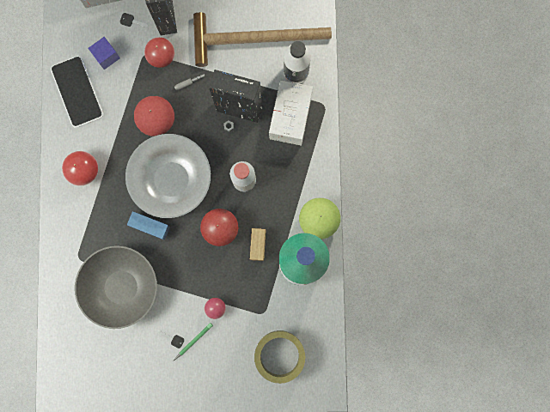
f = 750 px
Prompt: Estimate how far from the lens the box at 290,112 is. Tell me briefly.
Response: Looks like 4.9 feet.

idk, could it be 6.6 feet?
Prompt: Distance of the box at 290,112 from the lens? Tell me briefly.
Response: 4.9 feet from the camera.

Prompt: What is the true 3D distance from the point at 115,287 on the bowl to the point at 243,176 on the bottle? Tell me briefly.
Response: Around 1.2 feet.

